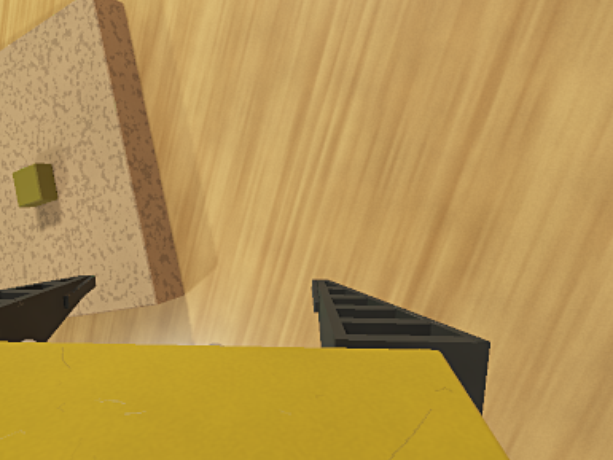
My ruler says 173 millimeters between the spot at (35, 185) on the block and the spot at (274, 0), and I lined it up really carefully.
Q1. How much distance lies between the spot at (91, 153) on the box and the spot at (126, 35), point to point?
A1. I get 73 millimeters.

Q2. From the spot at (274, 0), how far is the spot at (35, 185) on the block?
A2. It's 173 millimeters, as stated.

